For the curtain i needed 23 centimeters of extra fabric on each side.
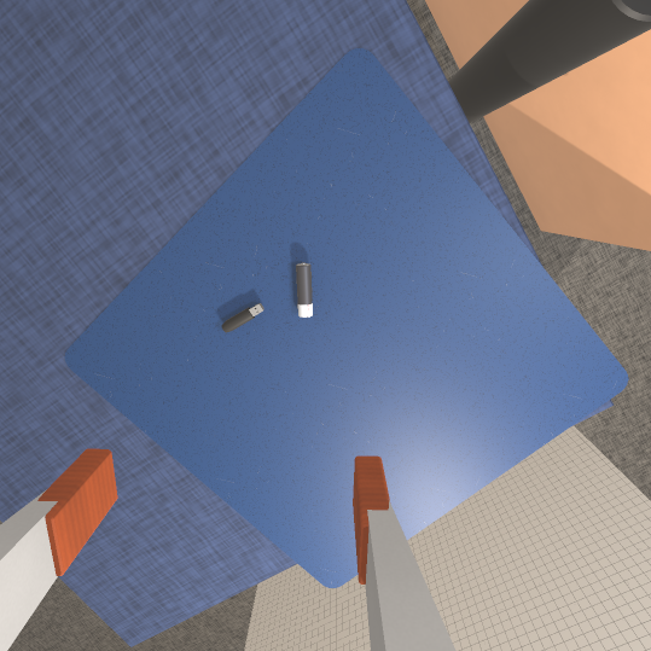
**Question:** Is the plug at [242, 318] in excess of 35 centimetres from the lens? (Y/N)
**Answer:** Y

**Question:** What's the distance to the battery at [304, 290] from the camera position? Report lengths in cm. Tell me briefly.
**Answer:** Roughly 40.5 centimetres.

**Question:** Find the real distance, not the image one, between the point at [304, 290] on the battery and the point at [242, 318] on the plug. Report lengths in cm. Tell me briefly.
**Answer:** Roughly 6.8 centimetres in a straight line.

